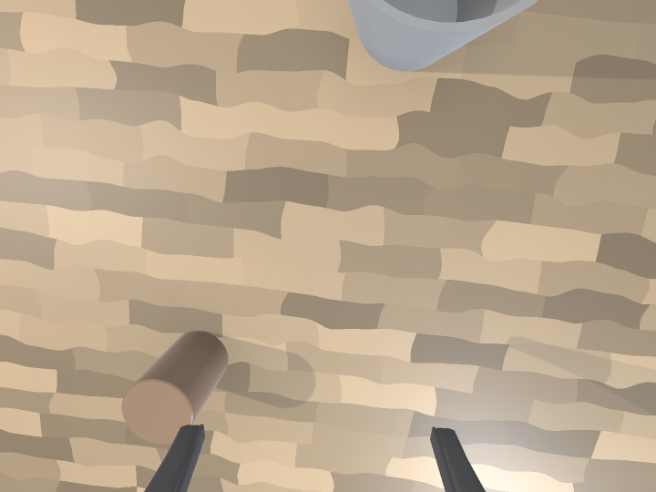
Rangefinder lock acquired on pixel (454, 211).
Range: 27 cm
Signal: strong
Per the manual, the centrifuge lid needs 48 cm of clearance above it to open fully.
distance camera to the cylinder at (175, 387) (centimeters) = 23
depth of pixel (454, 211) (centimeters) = 27
